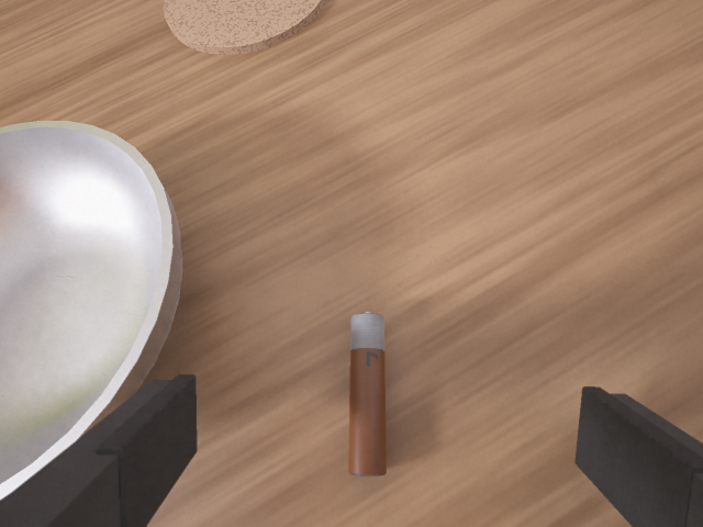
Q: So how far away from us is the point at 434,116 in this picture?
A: 6.3 inches
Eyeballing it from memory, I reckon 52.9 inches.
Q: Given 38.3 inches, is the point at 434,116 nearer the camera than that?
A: Yes
